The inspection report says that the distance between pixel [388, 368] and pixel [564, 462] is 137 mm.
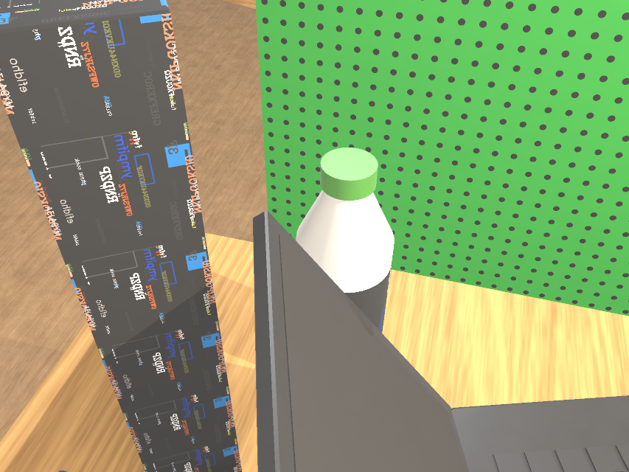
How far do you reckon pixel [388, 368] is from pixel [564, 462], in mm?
137
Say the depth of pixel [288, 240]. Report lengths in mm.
266
